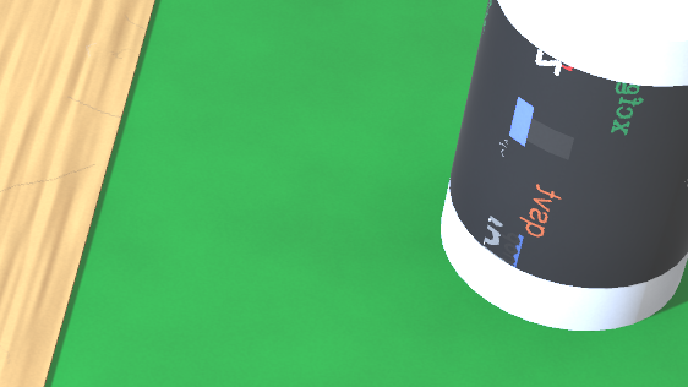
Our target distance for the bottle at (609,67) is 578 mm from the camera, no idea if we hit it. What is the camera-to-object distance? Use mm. 511 mm
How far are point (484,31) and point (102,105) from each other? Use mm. 117 mm
